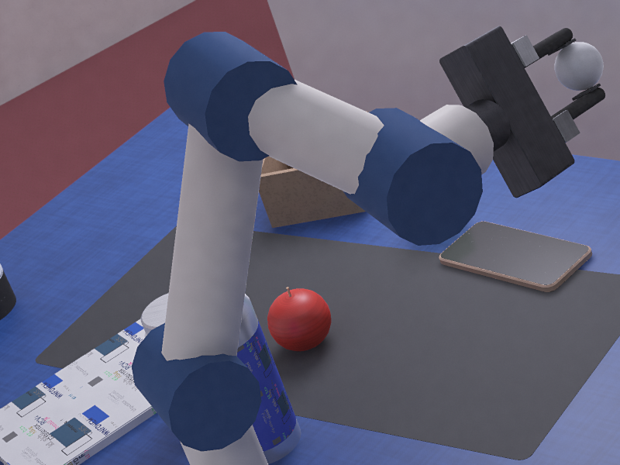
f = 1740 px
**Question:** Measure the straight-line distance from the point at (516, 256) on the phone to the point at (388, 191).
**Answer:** 53 centimeters

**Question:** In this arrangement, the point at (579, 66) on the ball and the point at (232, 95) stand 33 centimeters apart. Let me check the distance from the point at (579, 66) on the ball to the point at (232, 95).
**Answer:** 33 centimeters

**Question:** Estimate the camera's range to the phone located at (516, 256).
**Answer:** 178 centimeters

